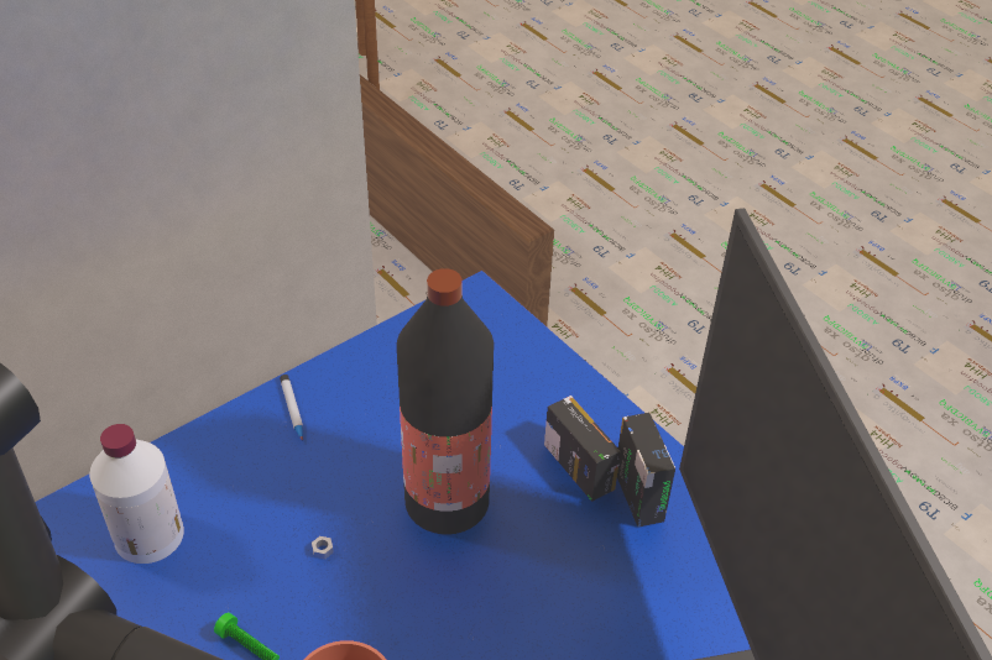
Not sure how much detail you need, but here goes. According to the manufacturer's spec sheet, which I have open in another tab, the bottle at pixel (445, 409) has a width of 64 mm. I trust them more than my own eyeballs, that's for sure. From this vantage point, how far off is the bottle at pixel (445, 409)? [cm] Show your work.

Real size ≈ 6.4 cm (given)
Edges: (400, 401), (491, 401)
Size in the image = 491 − 400 = 91 px
Focal length ≈ 1190 px
Depth = focal length × real size / size in the image = 1190 × 6.4 / 91 = 83.7 cm
